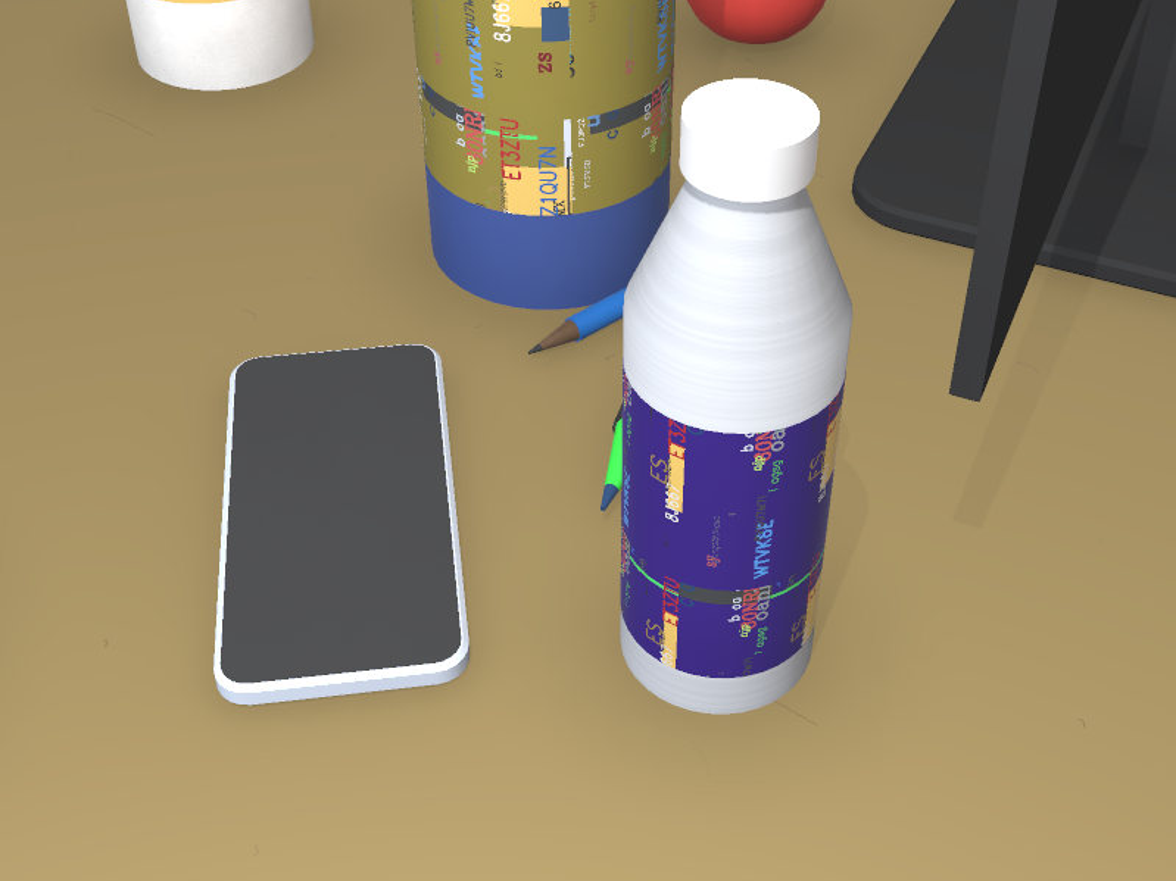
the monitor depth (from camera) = 64 centimeters.
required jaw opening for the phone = 7 centimeters.
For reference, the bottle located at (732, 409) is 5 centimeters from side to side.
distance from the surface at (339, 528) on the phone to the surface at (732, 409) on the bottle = 15 centimeters.
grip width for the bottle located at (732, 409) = 5 centimeters.
